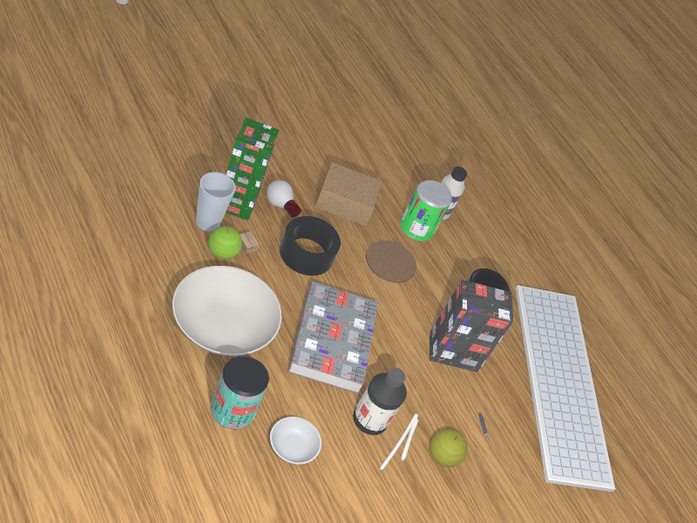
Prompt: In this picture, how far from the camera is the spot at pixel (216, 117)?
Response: about 1.99 m

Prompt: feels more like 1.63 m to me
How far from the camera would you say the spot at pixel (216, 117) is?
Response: about 1.99 m

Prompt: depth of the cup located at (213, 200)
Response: about 1.71 m

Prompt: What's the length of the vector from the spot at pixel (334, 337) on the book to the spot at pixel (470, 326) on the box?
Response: about 0.24 m

